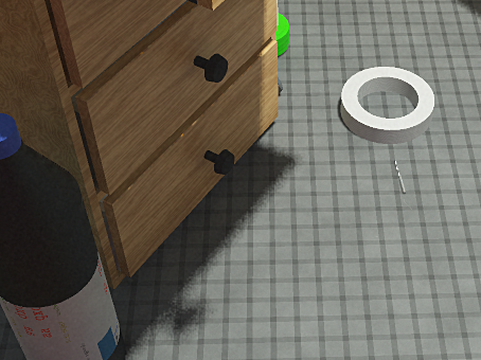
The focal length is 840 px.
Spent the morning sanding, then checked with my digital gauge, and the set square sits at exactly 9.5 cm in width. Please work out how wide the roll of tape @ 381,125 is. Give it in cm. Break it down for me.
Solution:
Depth ≈ 102.0 cm
Edge pixels: (341, 105), (433, 105)
Size in the image = 433 - 341 = 92 px
Actual size = depth * size in the image / focal length = 102.0 * 92 / 840 = 11.2 cm
